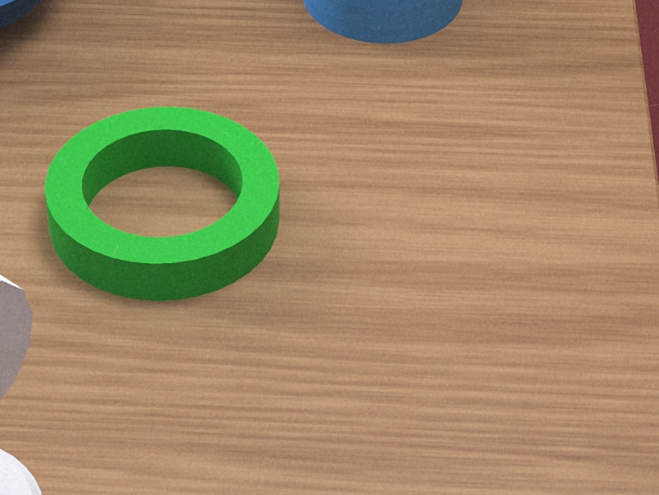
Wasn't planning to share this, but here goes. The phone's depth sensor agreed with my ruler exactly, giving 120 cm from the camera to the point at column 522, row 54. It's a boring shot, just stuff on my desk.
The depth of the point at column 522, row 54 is 120 cm.
